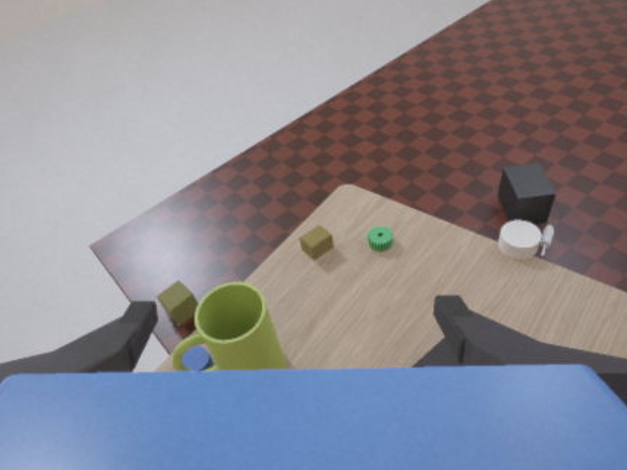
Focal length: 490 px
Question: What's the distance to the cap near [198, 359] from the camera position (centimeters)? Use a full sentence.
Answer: The distance from the camera to the cap near [198, 359] is 50.2cm.

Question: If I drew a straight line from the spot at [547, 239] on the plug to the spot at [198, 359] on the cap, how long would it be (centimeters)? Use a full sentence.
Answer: As the crow flies, the spot at [547, 239] on the plug to the spot at [198, 359] on the cap is 40.8cm.

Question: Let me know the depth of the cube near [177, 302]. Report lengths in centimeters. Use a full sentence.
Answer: In camera coordinates, the cube near [177, 302] has a depth of 53.9cm.

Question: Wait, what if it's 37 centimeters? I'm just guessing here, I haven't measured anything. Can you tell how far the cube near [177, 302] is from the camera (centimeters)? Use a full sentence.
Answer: Along the camera's viewing axis, the cube near [177, 302] is 53.9cm out.

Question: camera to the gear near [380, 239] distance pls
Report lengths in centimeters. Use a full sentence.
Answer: The distance from the camera to the gear near [380, 239] is 58.7cm.

